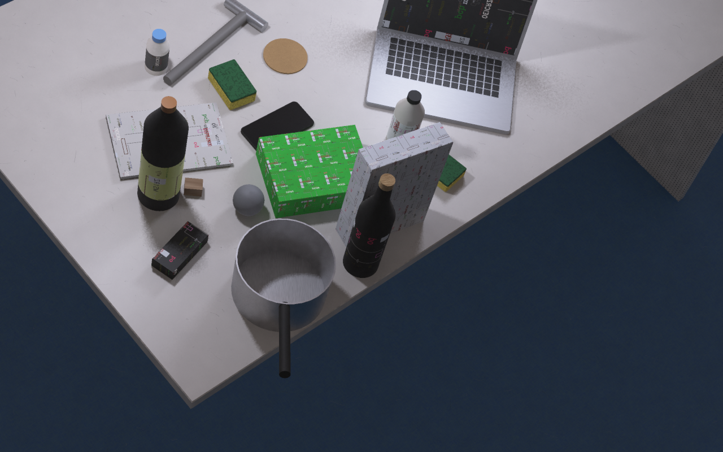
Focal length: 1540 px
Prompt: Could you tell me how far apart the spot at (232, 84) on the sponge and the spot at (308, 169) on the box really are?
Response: Approximately 0.3 m

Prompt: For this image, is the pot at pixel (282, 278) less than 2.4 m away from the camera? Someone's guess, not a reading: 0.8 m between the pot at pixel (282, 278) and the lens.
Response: No

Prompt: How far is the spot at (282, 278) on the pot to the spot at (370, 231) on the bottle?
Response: Approximately 0.2 m

